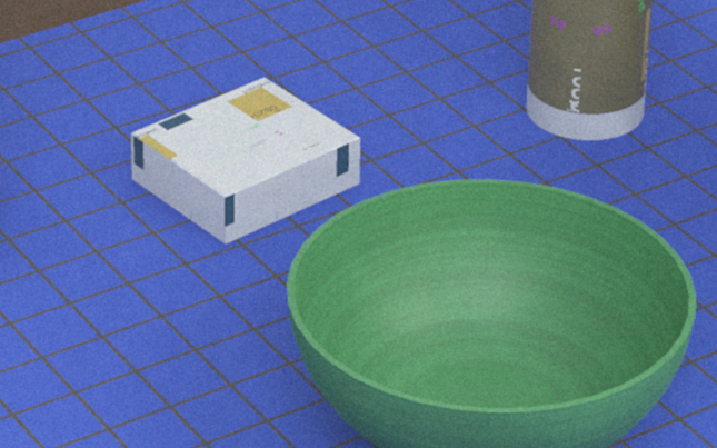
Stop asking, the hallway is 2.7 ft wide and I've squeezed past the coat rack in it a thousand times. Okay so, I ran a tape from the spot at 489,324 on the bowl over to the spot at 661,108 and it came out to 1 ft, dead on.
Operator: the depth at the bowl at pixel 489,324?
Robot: 6 ft
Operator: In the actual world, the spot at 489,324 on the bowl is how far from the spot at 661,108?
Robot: 1 ft
